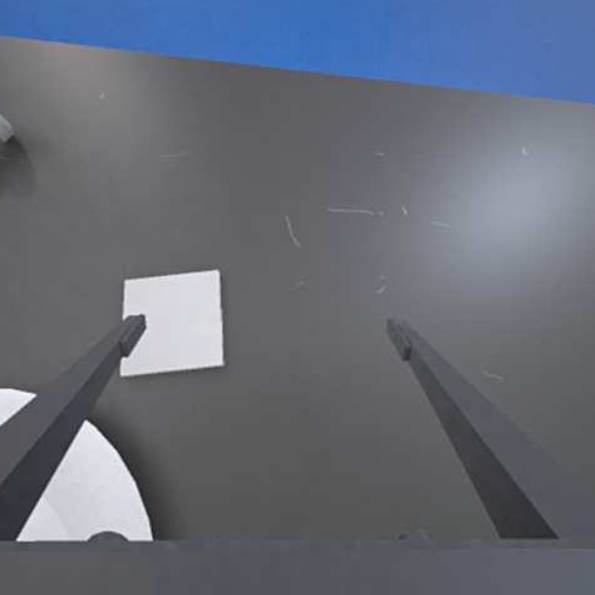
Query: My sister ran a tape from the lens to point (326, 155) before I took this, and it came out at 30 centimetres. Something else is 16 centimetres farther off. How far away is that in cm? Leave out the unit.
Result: 46
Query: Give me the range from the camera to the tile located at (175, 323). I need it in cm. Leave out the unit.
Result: 24.9
